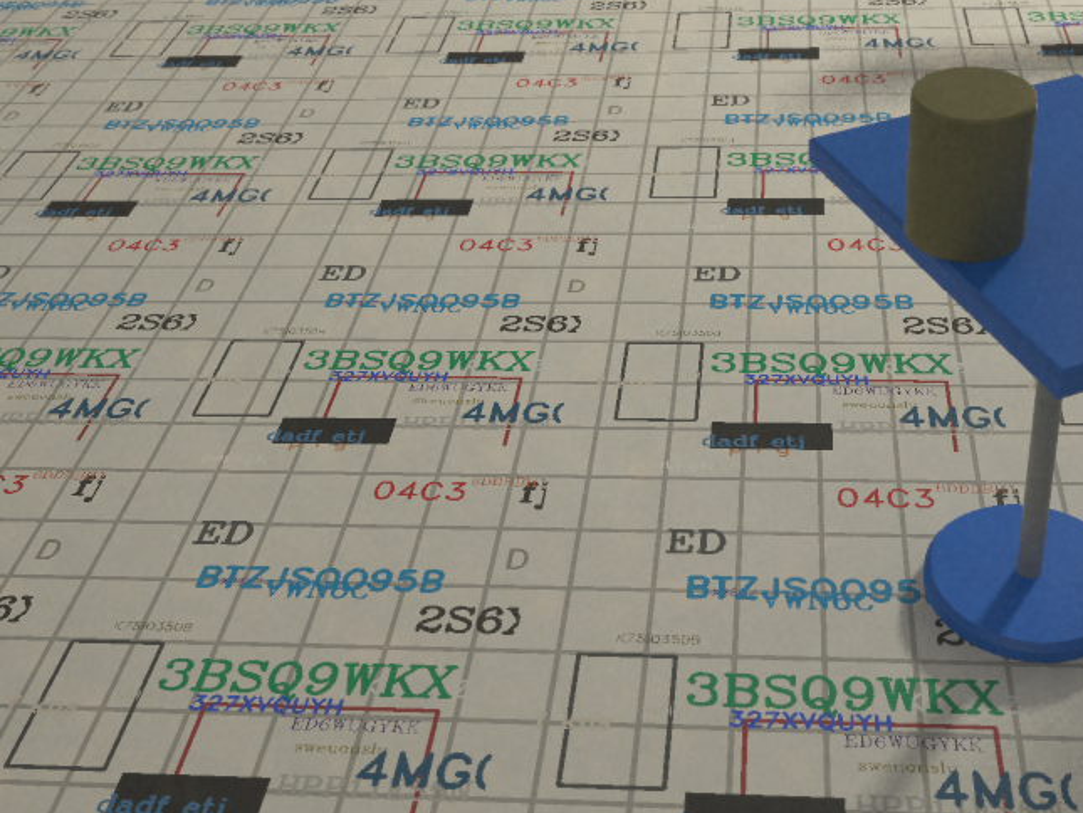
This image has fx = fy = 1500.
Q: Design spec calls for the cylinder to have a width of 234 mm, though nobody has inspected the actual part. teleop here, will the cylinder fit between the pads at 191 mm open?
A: Yes
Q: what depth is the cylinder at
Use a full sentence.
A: Seen from the camera, the cylinder lies at a depth of 333 mm.
